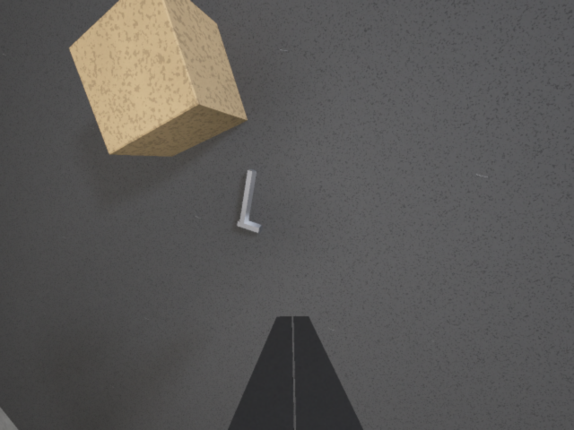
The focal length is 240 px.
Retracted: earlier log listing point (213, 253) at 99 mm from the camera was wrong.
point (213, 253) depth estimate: 244 mm
